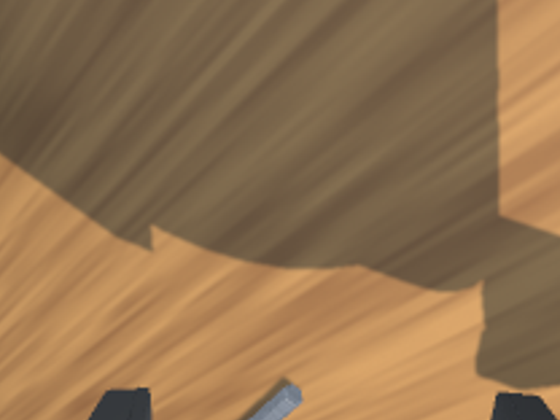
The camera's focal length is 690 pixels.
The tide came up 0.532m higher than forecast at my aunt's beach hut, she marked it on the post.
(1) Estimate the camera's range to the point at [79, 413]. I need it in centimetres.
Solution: 21.3 centimetres
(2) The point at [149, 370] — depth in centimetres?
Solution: 18.7 centimetres
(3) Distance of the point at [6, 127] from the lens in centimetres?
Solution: 15.8 centimetres
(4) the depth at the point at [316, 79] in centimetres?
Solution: 11.8 centimetres
